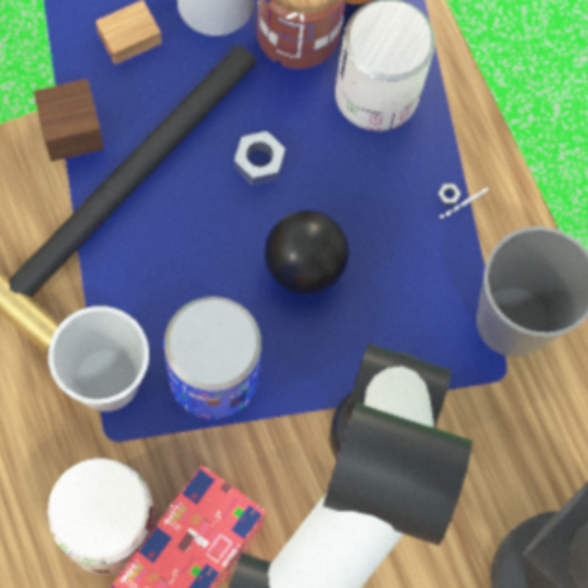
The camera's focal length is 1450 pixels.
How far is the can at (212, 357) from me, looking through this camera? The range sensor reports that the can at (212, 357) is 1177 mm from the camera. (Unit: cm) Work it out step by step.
Distance from the camera = 117.7 cm (as stated)
So the depth is 117.7 cm.
